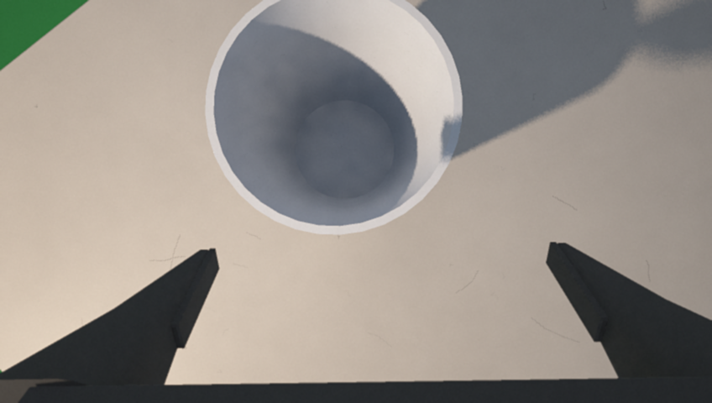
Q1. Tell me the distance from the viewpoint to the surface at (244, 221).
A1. 273 mm

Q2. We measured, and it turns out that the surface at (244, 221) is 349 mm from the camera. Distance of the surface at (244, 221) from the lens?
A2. 349 mm

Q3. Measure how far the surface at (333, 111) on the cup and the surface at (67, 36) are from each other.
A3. 213 mm

